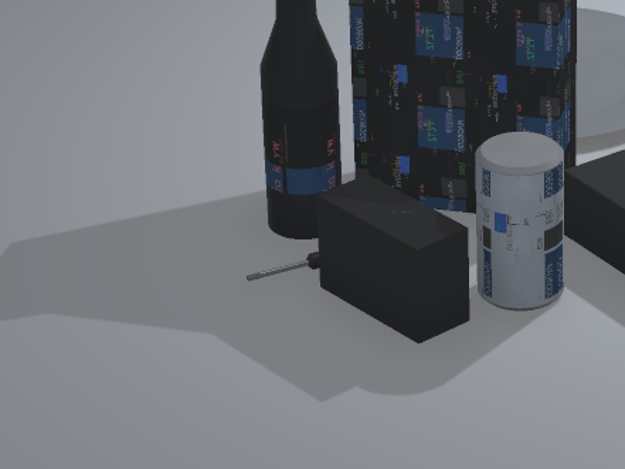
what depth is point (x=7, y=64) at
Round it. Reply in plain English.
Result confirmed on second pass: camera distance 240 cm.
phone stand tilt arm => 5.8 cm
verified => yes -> That's given as 240 cm.
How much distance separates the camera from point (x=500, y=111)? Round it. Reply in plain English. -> 213 cm from the camera.
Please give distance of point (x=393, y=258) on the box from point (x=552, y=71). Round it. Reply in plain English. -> It comes to 18 cm.
